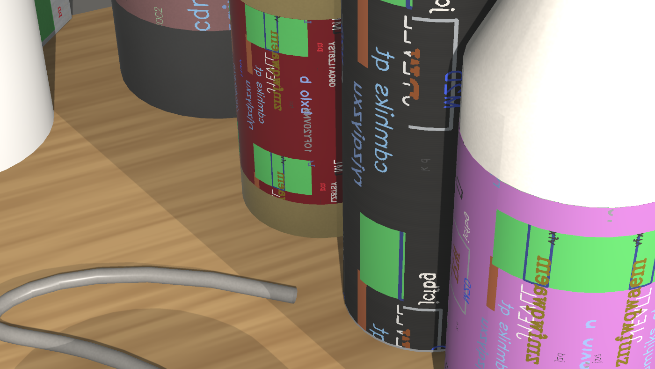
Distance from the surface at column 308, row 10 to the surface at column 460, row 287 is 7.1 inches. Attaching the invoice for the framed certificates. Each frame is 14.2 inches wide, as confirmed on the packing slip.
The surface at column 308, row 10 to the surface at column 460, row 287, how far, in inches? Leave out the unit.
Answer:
7.1
